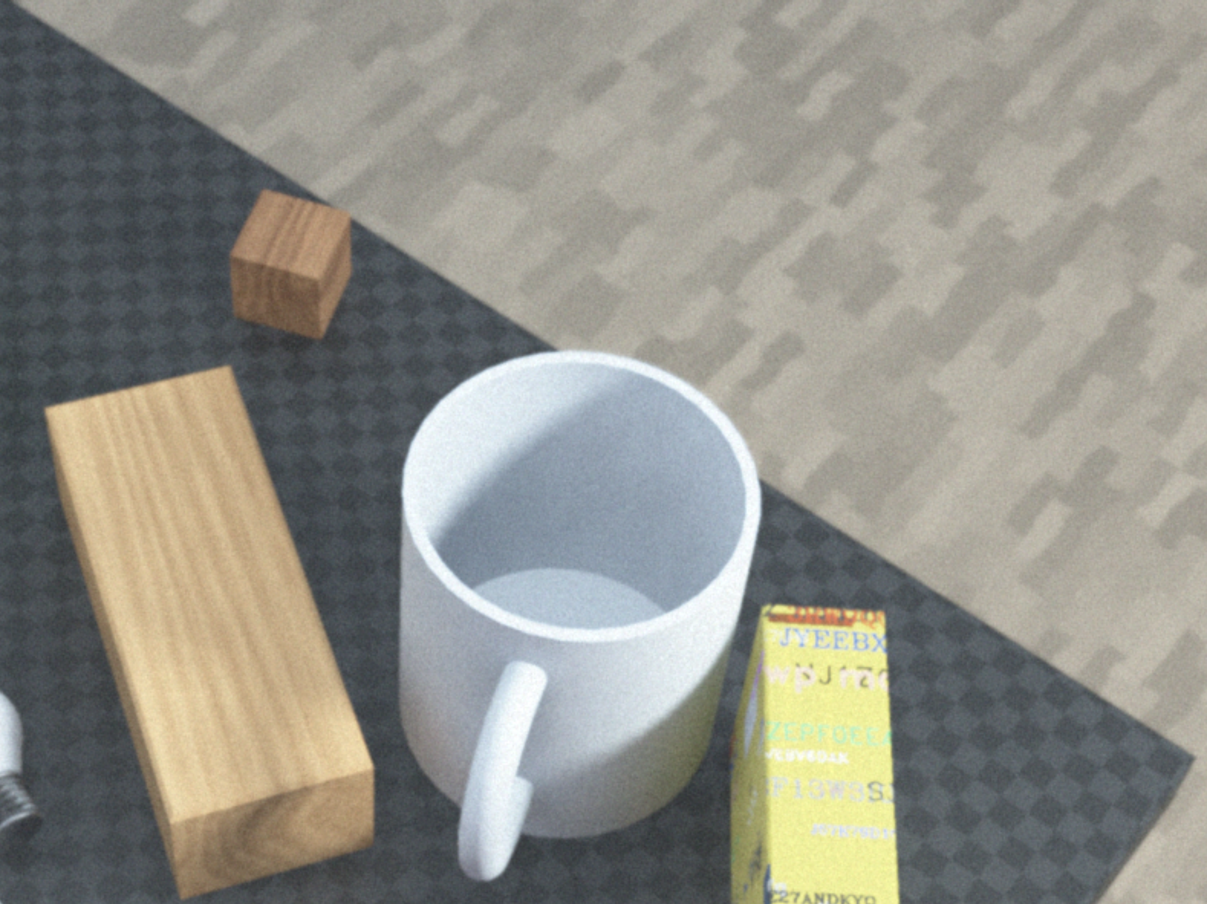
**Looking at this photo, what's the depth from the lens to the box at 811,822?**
That's 56.3 cm.

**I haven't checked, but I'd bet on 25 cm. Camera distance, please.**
I'd estimate 56.3 cm.

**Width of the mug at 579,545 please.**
8 cm, roughly.

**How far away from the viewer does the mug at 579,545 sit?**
It's about 66.5 cm away.

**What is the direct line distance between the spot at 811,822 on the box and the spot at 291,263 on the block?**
Roughly 23.8 cm.

